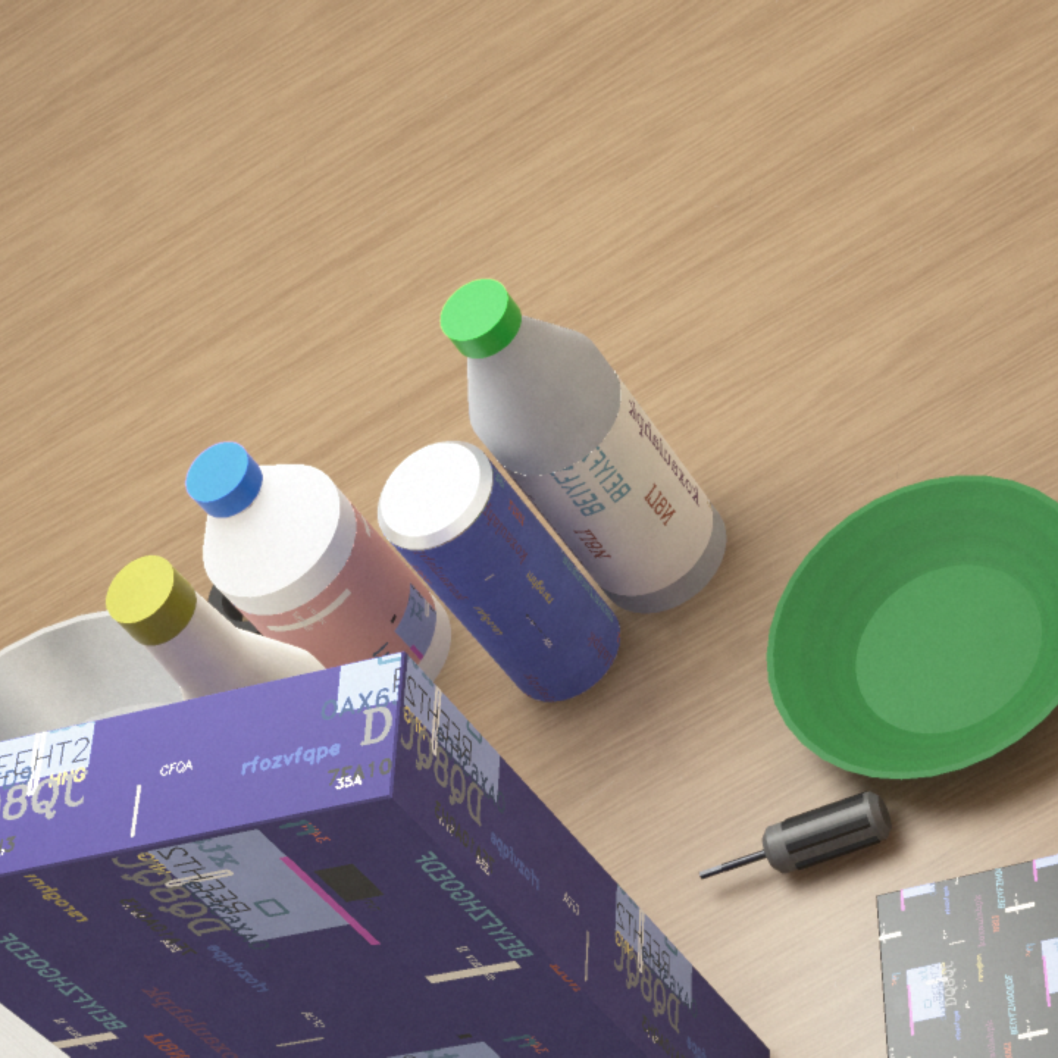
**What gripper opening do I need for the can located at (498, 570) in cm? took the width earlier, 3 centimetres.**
No need to estimate: it's 3 centimetres.

